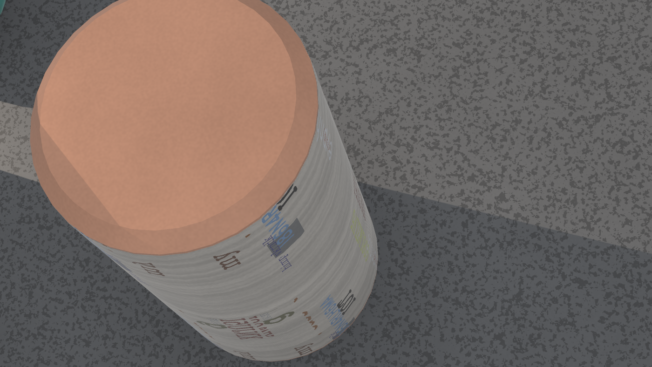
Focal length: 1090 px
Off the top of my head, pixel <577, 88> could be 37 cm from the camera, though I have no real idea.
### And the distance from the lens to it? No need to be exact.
Around 35 cm

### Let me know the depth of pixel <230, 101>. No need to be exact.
Around 24 cm

